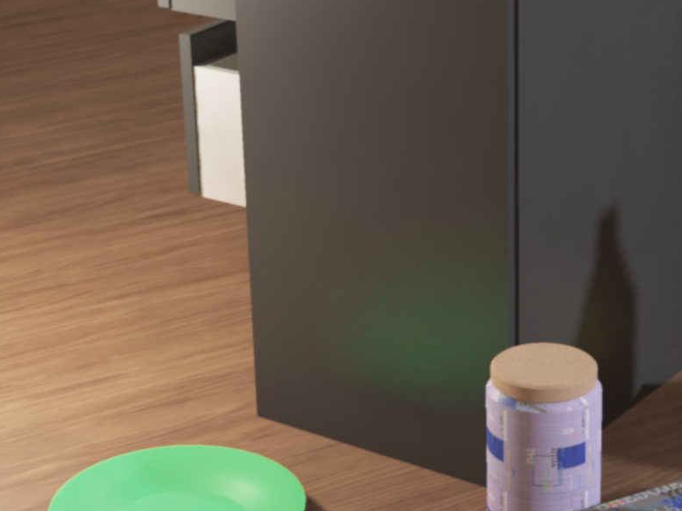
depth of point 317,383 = 1.83 m
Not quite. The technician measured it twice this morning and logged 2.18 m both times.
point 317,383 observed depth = 2.18 m
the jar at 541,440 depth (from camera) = 1.92 m
